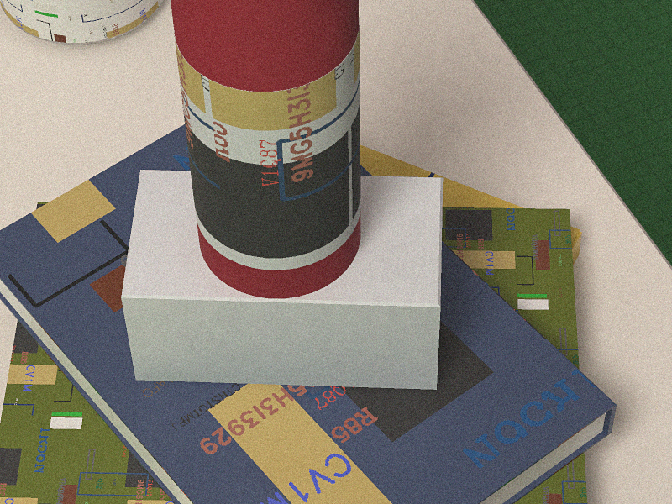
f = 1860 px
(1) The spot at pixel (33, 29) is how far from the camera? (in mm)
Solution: 784
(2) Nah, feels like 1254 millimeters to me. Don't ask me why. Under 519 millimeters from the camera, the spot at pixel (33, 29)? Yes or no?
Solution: No.
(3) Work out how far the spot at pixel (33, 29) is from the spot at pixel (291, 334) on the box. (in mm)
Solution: 243
